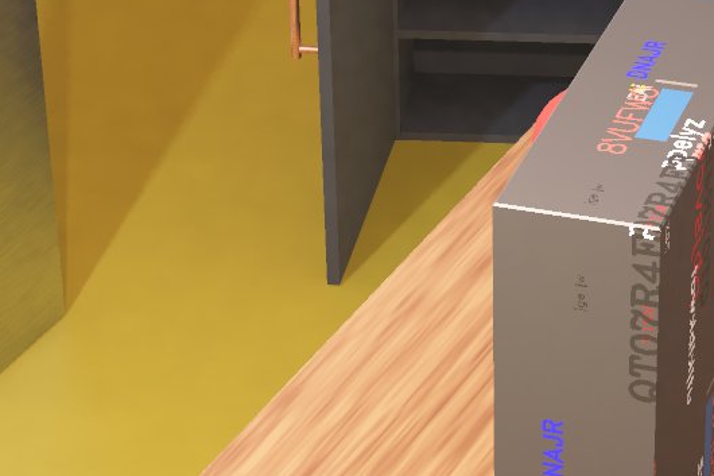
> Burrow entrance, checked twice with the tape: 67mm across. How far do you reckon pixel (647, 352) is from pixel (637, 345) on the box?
4mm
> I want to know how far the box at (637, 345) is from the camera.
964mm
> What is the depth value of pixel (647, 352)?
964mm
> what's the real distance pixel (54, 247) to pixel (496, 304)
2128mm
